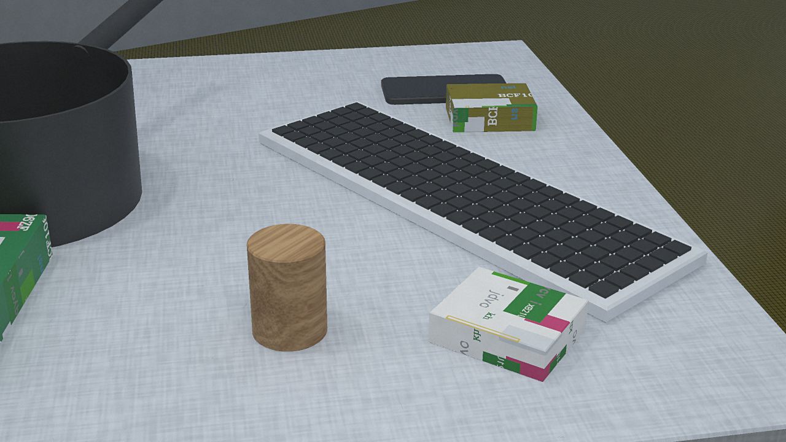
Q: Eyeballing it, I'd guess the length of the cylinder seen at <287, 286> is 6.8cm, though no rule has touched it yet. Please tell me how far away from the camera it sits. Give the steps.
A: True span ≈ 9.0 cm
Opposite edges: (285, 224), (290, 351)
Apparent span = √((290 - 285)² + (351 - 224)²) = 127 px
Focal length ≈ 1050 px
Distance = focal length × true span / apparent span = 1050 × 9.0 / 127 = 74.4 cm
